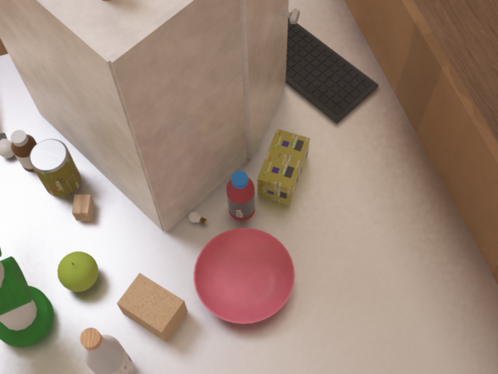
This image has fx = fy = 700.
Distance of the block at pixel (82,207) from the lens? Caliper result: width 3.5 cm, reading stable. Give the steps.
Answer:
Physical span ≈ 3.5 cm (from the question)
Edges: (73, 206), (93, 208)
Span in the image = √((93 - 73)² + (208 - 206)²) = 20 px
Distance = focal length · physical span / span in the image = 700 · 3.5 / 20 = 122.5 cm
